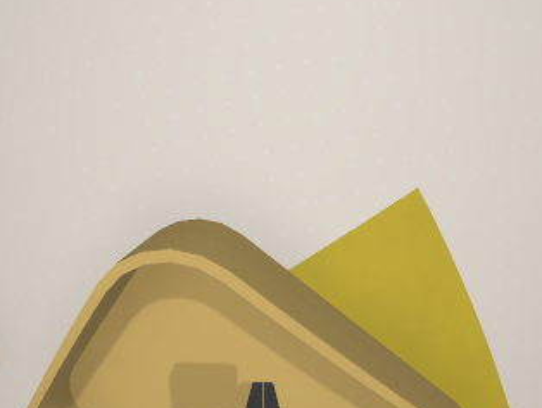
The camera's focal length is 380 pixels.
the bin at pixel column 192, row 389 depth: 23.4 cm
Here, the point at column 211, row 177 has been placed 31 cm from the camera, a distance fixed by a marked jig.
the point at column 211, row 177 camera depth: 31 cm
